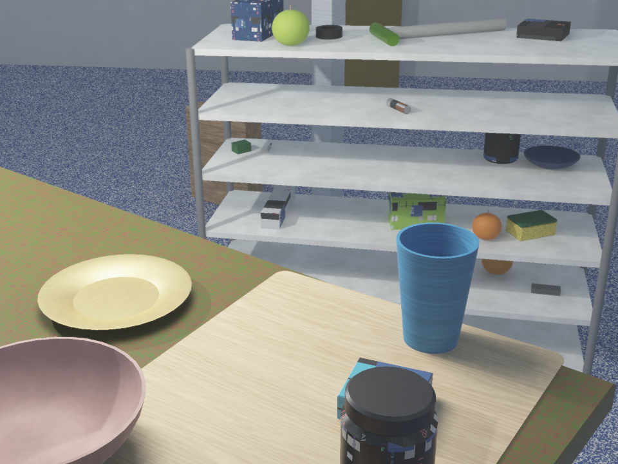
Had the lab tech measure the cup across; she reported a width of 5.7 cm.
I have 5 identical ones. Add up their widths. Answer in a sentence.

That would be 28.5 cm.

